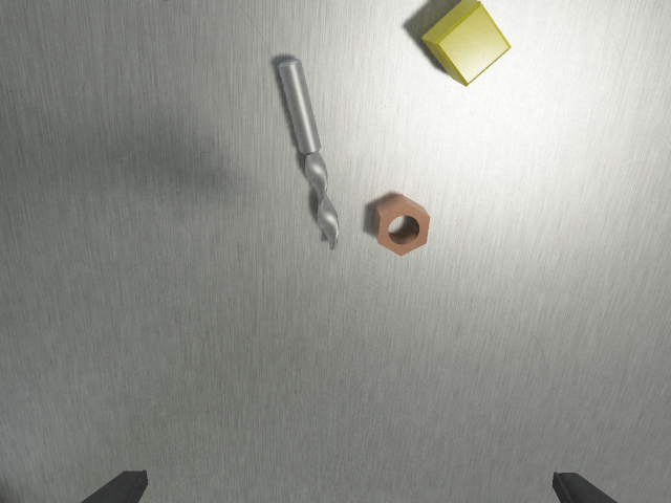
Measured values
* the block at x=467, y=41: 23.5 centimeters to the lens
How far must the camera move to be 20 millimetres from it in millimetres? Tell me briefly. That comes to 215 millimetres.
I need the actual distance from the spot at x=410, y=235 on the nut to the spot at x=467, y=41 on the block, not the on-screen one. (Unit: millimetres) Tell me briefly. It comes to 100 millimetres.
